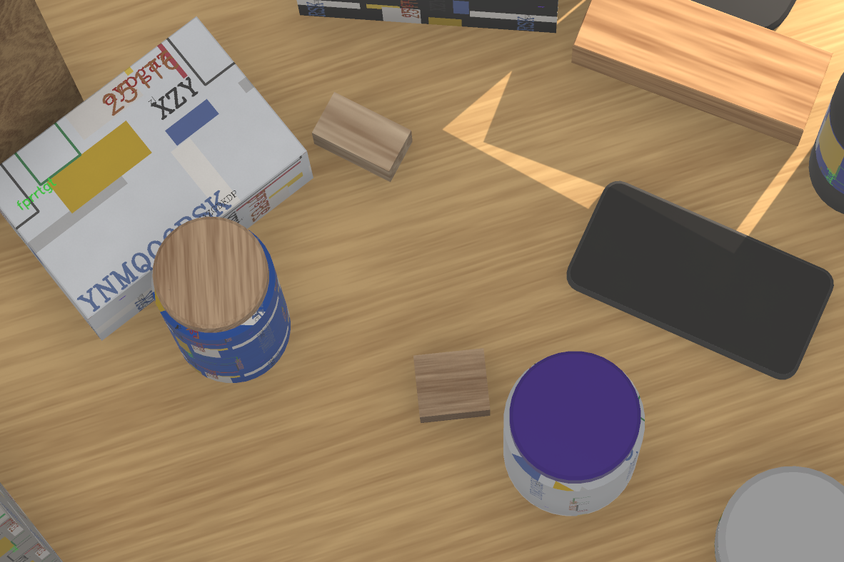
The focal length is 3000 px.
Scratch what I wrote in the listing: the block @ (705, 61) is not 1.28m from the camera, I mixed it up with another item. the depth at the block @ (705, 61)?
1.74m
